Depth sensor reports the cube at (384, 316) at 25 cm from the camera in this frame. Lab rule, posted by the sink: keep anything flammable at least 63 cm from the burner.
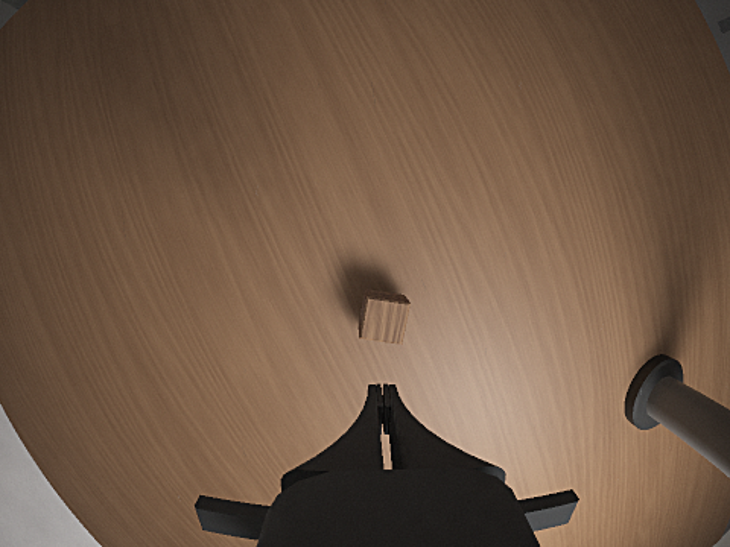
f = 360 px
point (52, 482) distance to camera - 30 cm.
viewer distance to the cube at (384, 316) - 25 cm.
